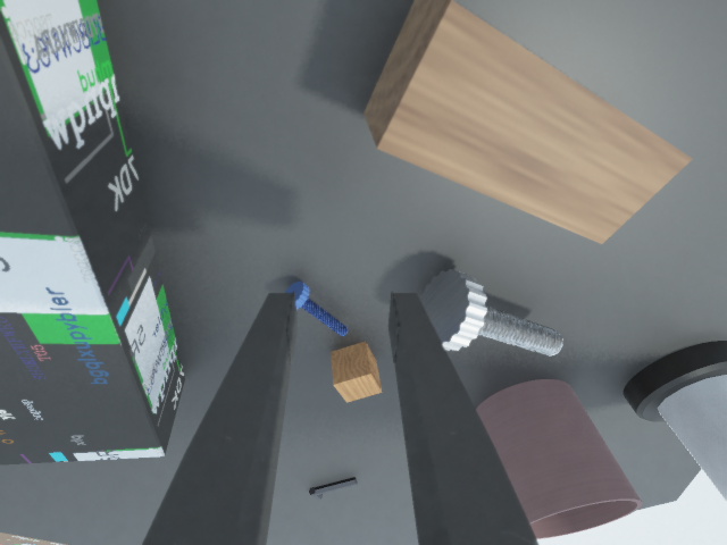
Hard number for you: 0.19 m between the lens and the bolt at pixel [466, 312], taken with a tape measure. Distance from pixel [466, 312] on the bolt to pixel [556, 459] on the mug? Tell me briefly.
Straight line: 0.182 m.
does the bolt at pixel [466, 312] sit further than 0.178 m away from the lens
Yes.
